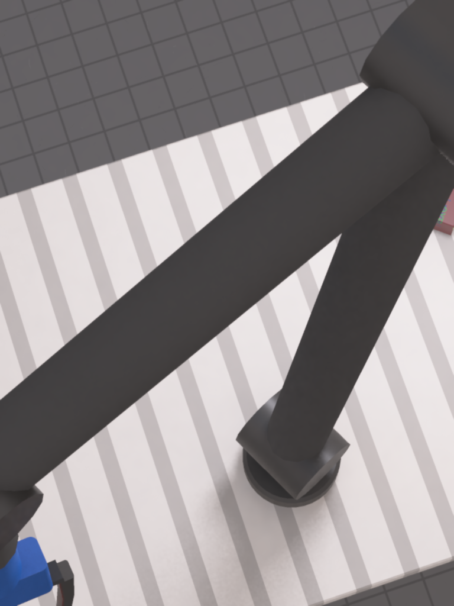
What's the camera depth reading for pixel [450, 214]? 5.8ft
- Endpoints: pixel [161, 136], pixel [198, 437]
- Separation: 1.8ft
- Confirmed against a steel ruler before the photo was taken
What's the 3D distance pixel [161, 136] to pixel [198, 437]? 1.8ft
